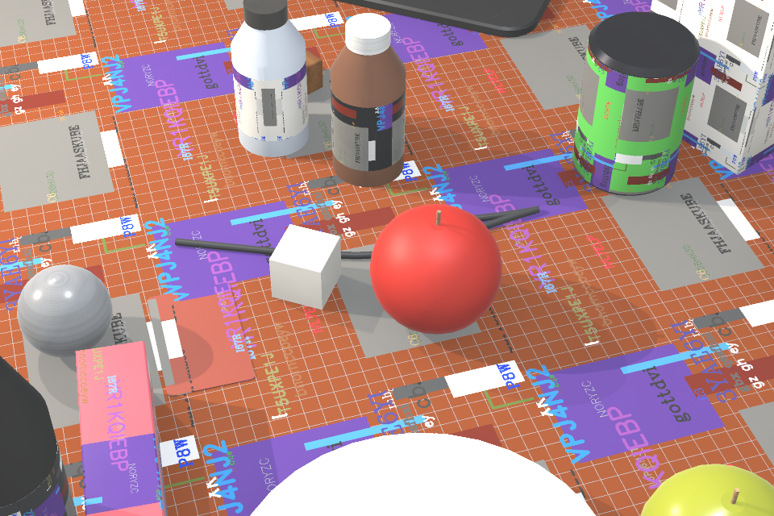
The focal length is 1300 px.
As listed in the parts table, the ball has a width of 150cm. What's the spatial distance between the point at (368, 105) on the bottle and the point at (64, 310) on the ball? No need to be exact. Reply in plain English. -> Roughly 25cm.
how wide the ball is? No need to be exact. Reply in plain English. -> Roughly 6cm. The 150cm figure must have the wrong number or unit.
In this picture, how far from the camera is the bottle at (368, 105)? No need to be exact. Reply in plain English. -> About 87cm.
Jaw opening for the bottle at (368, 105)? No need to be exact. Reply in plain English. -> I'd put it at 5cm.
